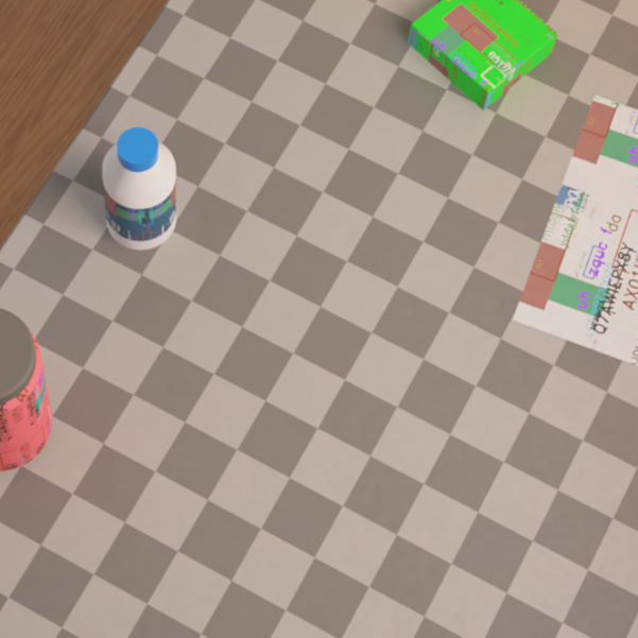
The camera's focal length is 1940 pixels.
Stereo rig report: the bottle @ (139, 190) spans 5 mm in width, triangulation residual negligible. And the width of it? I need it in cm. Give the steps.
5 mm can't be right, so I'll go by the picture.
Depth ~ 140.3 cm
Edge pixels: (103, 188), (175, 188)
Size in pixels = 175 - 103 = 72 px
Actual size = depth * size in pixels / focal length = 140.3 * 72 / 1940 = 5.2 cm
